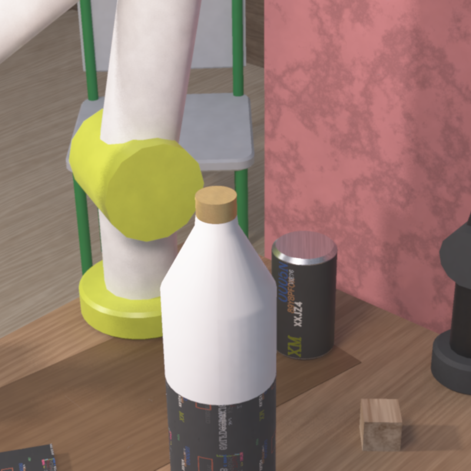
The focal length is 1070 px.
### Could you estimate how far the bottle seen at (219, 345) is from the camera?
Approximately 787 millimeters

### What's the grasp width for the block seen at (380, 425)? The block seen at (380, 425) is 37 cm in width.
I think there's been a mix-up: it looks like 37 millimeters, not 37 cm.

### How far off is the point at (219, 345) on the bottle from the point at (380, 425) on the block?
Approximately 262 millimeters

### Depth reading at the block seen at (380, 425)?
Approximately 975 millimeters

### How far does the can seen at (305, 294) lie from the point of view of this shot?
Approximately 1073 millimeters

